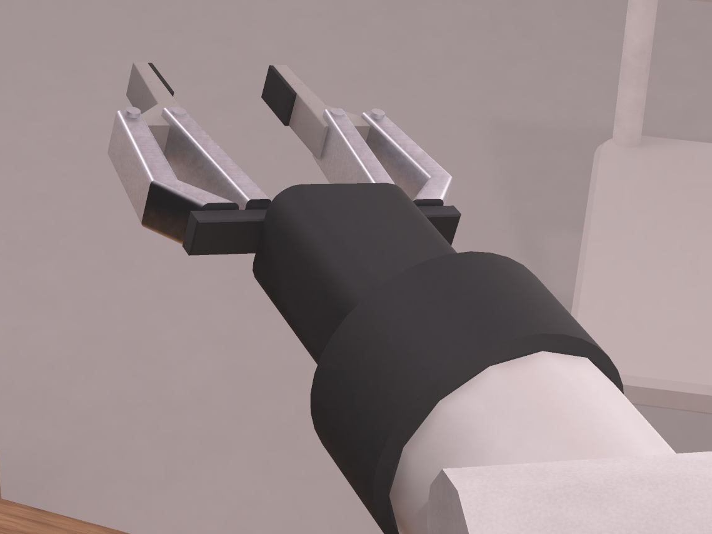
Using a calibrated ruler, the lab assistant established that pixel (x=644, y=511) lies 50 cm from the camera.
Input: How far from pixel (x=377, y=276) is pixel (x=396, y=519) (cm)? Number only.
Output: 8
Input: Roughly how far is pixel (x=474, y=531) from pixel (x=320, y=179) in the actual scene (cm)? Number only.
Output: 278.3
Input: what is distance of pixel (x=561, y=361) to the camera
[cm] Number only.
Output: 56.8
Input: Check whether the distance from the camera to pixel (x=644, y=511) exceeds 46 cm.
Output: Yes
